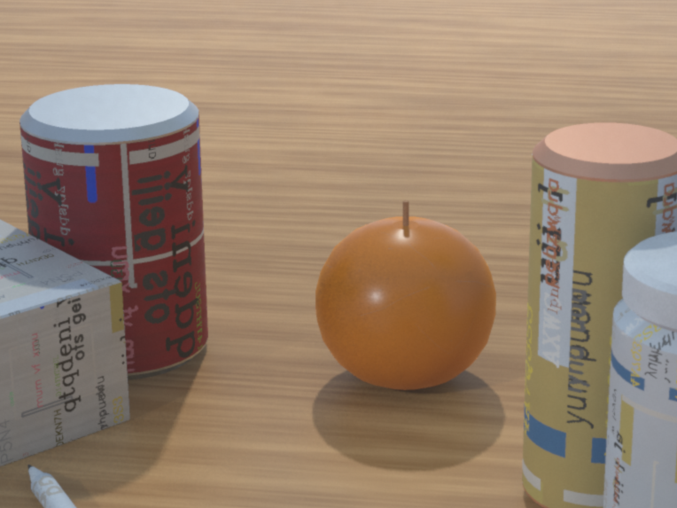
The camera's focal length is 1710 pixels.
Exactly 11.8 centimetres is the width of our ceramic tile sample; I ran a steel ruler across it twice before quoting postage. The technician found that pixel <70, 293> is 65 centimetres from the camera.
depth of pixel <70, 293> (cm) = 65
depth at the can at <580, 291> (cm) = 57.1
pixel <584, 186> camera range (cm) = 55.8
